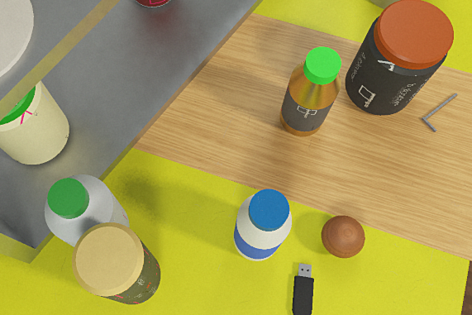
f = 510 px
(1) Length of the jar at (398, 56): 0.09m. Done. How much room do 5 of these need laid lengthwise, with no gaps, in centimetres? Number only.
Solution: 45
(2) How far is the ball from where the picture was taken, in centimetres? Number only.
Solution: 33.8
